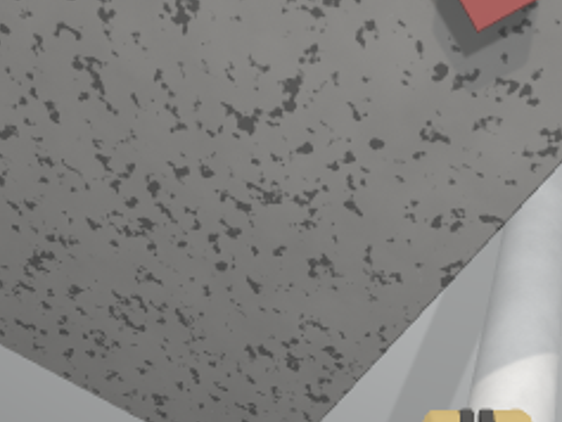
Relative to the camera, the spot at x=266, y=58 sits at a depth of 0.44 meters.
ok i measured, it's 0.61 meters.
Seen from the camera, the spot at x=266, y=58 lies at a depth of 0.61 meters.
